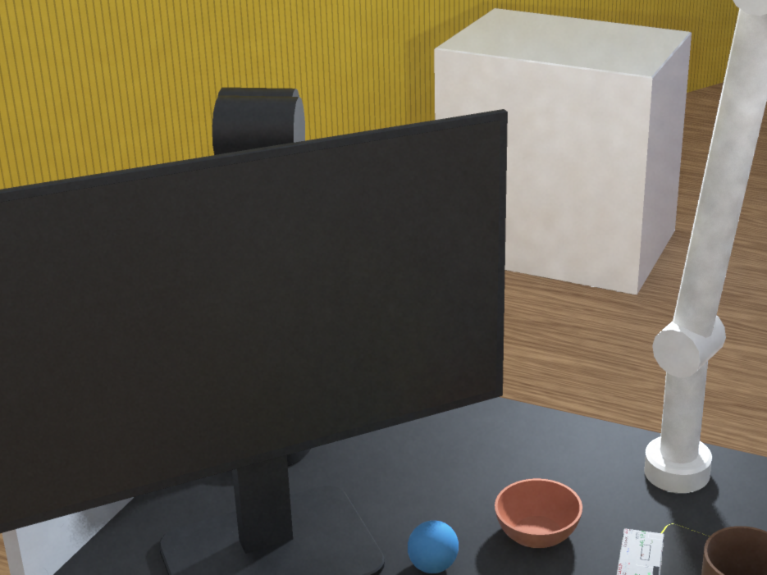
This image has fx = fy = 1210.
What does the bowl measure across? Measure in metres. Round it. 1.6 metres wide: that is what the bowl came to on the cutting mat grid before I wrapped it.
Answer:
1.6 metres can't be right. It looks like about 0.1 metres.
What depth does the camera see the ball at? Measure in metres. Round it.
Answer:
~1.3 metres.
